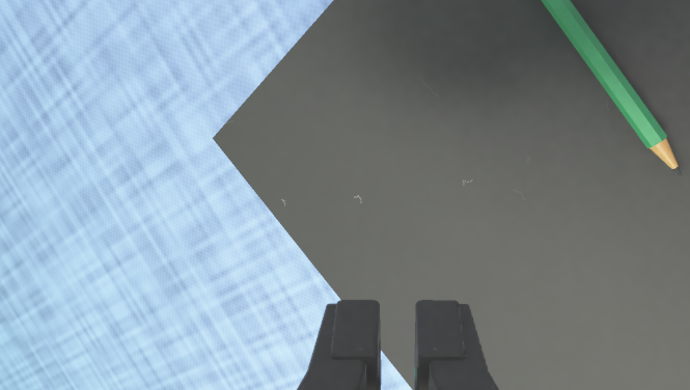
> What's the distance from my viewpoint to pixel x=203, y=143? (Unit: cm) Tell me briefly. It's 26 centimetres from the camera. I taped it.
26 centimetres.
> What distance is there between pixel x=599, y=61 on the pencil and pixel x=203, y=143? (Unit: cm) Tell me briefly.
Straight line: 16 centimetres.
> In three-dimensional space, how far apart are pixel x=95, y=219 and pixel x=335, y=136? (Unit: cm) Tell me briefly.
15 centimetres
